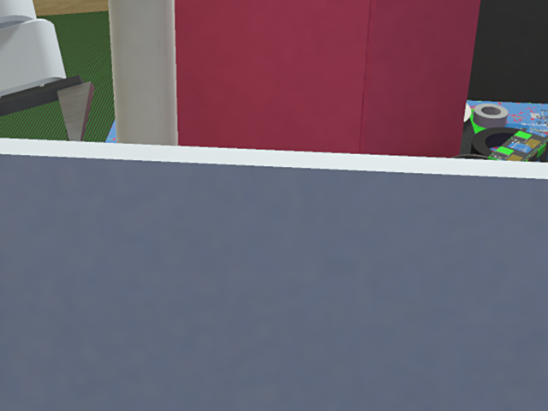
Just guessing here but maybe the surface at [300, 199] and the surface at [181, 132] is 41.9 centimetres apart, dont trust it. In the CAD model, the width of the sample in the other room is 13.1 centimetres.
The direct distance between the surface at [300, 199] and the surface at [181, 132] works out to 76.1 centimetres.
